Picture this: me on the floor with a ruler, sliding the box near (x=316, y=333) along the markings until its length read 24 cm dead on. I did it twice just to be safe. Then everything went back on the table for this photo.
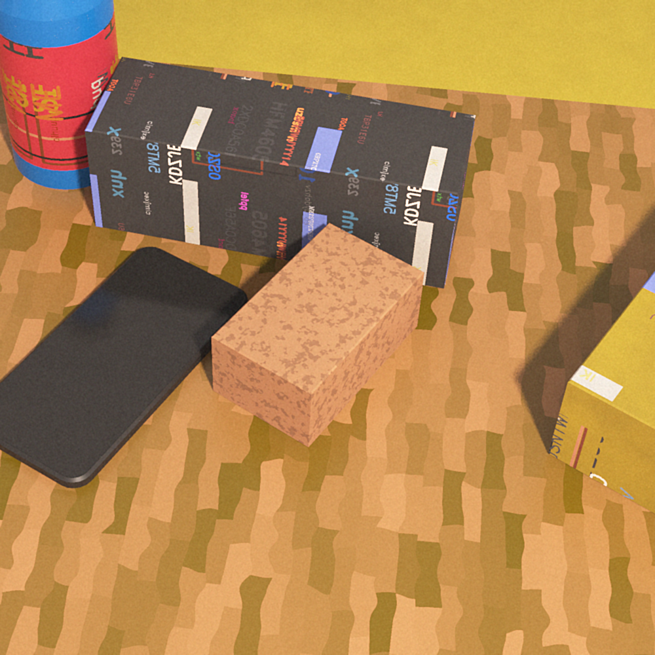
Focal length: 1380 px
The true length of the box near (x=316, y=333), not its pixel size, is 24 cm.
